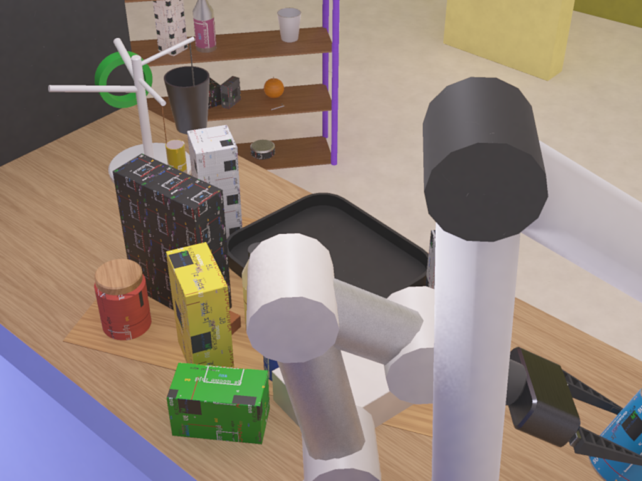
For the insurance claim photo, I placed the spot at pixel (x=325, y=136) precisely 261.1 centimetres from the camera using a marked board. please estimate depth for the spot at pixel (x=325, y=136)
261.1 centimetres
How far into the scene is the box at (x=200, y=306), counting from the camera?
95.1 centimetres
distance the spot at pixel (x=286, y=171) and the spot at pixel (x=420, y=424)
156.5 centimetres
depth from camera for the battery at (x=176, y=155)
124.3 centimetres
